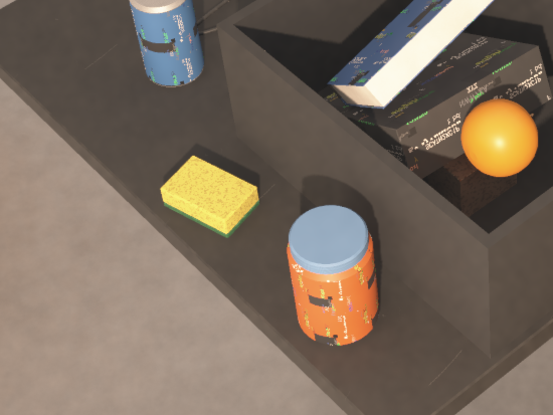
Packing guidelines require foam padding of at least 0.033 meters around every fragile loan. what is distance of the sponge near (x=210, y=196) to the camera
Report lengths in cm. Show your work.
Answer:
Actual size ≈ 9.3 cm
Opposite edges: (171, 176), (249, 216)
Apparent size = √((249 - 171)² + (216 - 176)²) = 88 px
Focal length ≈ 1670 px
Depth = focal length × actual size / apparent size = 1670 × 9.3 / 88 = 176.5 cm
